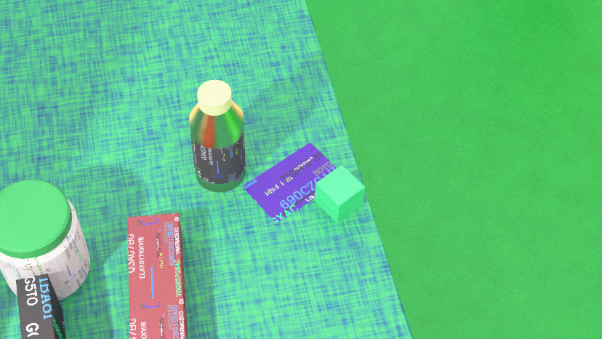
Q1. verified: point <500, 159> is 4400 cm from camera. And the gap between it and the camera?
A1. Roughly 175.8 cm. The 4400 cm figure must have the wrong number or unit.

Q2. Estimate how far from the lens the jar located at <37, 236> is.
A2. Roughly 75.3 cm from the viewpoint.

